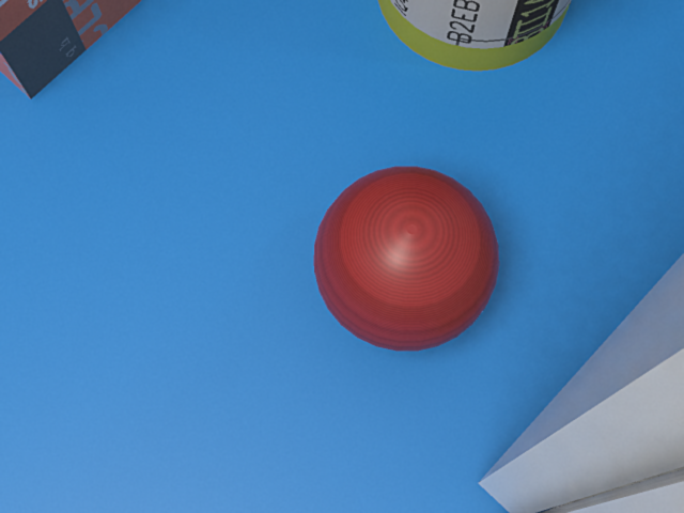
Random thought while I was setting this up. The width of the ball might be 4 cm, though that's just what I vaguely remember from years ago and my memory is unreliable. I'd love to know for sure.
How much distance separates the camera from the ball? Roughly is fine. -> ~26 cm
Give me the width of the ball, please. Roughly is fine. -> ~5 cm
